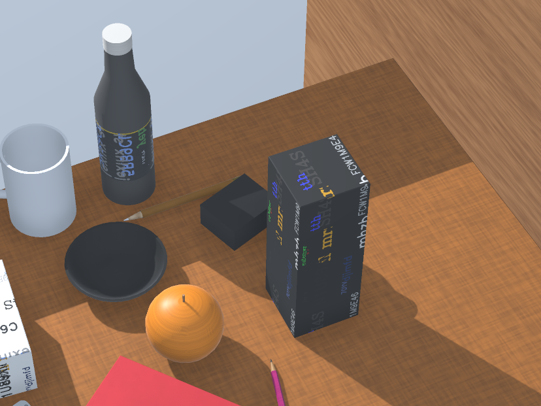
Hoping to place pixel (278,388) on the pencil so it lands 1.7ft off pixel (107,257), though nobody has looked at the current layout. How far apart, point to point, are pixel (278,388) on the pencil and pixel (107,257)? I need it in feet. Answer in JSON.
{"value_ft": 0.8}
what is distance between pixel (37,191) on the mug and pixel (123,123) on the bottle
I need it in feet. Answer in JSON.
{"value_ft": 0.4}
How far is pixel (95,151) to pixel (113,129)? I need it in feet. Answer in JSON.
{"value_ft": 1.7}
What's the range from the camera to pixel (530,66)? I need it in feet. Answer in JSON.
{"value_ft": 10.5}
